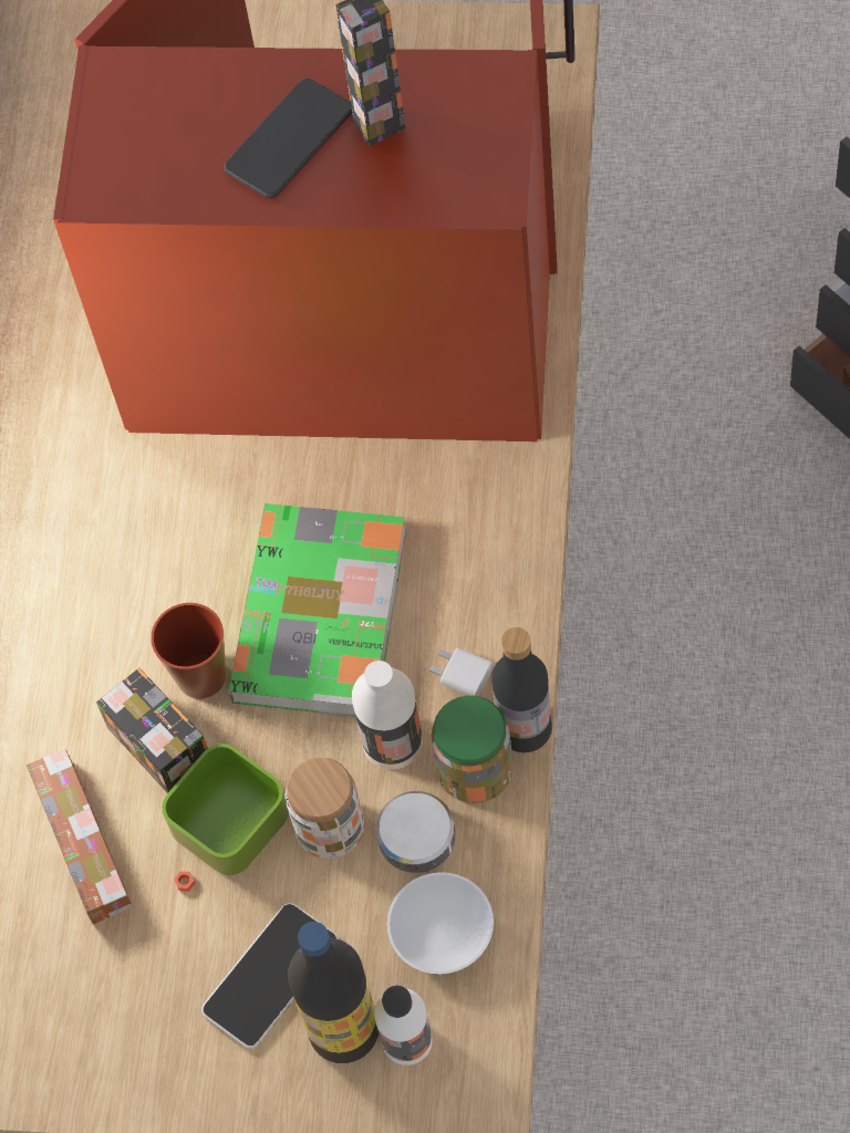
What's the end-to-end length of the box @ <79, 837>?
It's about 0.6ft long.
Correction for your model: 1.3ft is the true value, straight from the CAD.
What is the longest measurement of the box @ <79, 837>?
1.3ft, as you mentioned.
